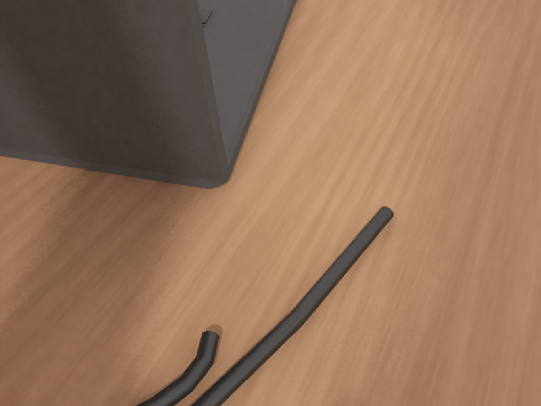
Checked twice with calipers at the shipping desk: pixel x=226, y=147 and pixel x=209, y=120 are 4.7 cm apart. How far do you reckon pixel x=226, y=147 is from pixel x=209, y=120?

The Euclidean distance from pixel x=226, y=147 to pixel x=209, y=120 measures 4.7 cm.

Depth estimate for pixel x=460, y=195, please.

Seen from the camera, pixel x=460, y=195 lies at a depth of 24.2 cm.

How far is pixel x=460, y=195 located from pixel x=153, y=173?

Measured point to point, pixel x=460, y=195 and pixel x=153, y=173 are 13.7 cm apart.

